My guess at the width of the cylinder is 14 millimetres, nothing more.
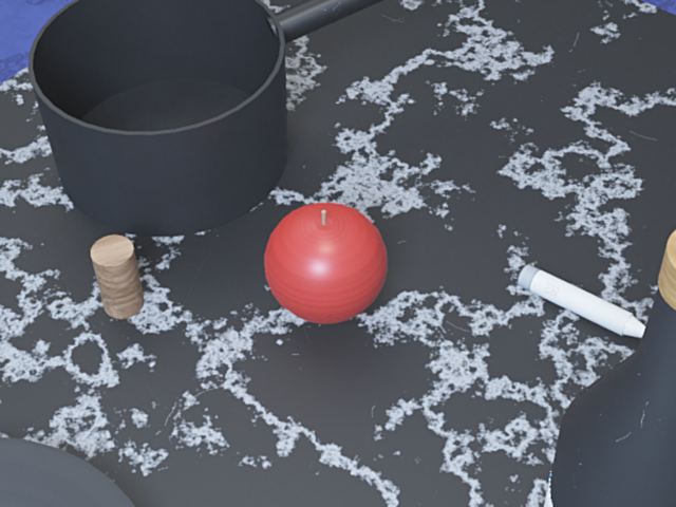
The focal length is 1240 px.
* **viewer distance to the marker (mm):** 773
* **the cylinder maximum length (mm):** 55
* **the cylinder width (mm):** 25
